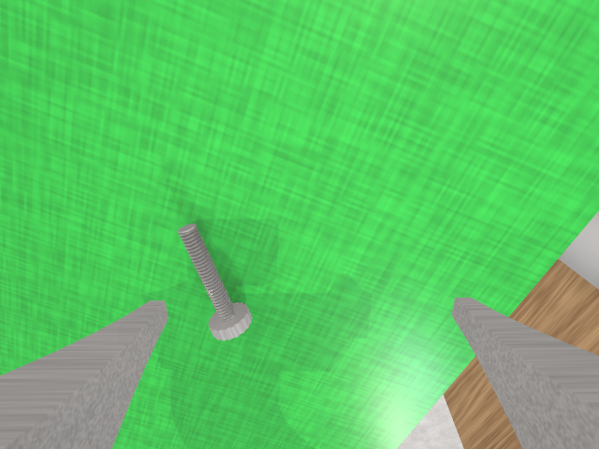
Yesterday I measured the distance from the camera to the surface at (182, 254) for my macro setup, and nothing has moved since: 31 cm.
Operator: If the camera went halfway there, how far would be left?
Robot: 15.5 cm
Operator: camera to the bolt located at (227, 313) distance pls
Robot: Approx. 30.2 cm
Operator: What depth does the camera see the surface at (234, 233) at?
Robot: Approx. 29.7 cm
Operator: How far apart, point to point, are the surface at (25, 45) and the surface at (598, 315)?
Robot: Approx. 95.8 cm
